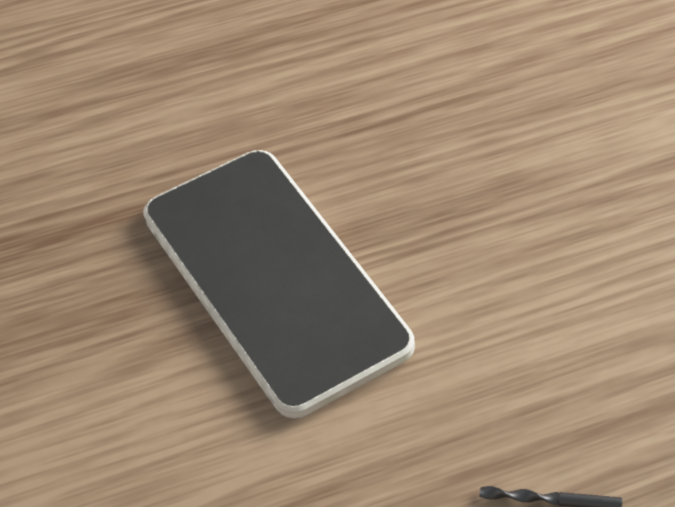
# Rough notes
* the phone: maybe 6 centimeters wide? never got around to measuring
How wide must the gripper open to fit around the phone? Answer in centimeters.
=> 6.9 centimeters
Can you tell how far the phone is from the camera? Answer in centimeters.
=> 73.4 centimeters
